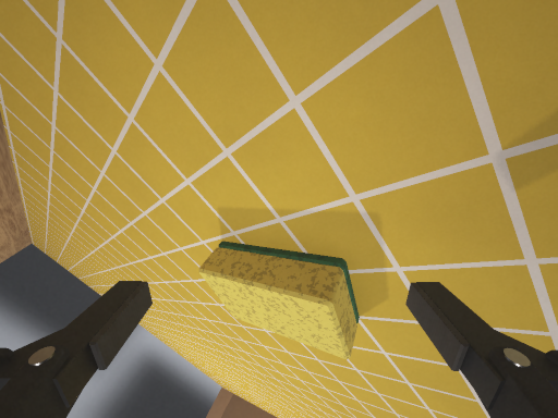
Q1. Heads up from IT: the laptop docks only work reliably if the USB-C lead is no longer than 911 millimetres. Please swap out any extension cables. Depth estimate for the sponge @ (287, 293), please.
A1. 131 millimetres or so.

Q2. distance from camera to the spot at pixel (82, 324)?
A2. Its depth is about 66 millimetres.

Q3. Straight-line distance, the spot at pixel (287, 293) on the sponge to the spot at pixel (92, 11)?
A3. Approximately 166 millimetres.

